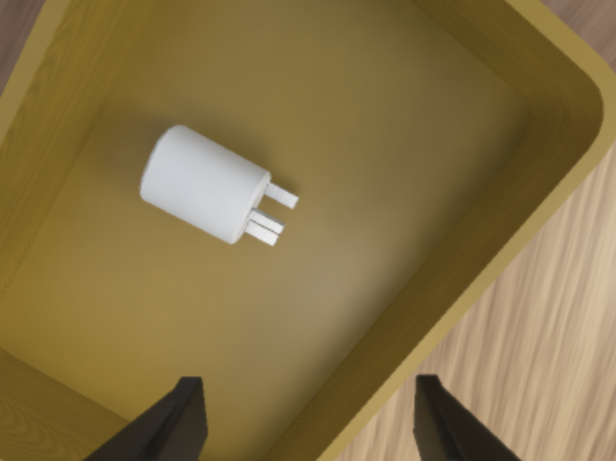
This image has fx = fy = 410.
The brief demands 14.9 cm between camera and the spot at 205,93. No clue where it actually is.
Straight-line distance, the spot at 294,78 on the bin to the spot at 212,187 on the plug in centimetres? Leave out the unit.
7
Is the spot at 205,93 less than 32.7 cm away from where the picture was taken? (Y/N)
Y
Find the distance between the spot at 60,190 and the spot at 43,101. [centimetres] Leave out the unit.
6.7
